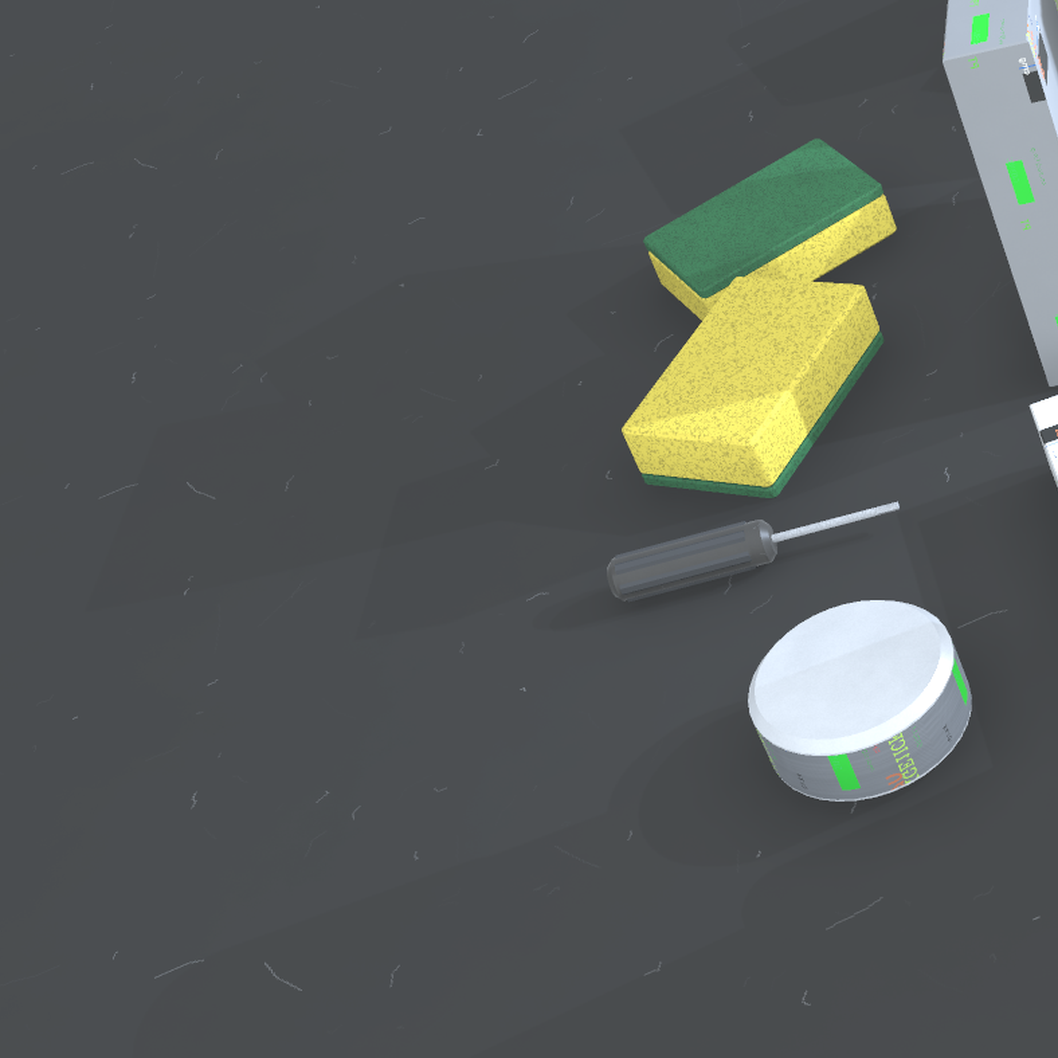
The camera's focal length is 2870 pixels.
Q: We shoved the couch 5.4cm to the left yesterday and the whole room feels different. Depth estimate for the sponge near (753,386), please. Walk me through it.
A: Actual size: about 12.1 cm
Opposite edges: (680, 488), (833, 284)
Size in pixels = sqrt((833 - 680)^2 + (488 - 284)^2) = 255 px
Depth = focal length * actual size / size in pixels = 2870 * 12.1 / 255 = 136.2 cm
